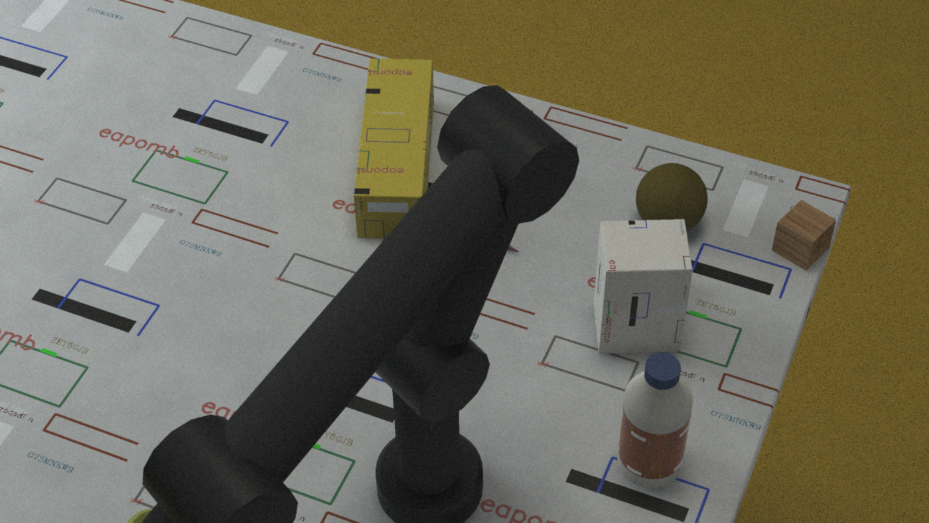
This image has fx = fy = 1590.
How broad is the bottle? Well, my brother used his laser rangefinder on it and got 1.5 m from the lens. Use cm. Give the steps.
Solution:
Depth = 150.0 cm (given)
Edges: (622, 416), (689, 424)
Size in the image = √((689 - 622)² + (424 - 416)²) = 67 px
Real size = depth × size in the image / focal length = 150.0 × 67 / 1590 = 6.3 cm
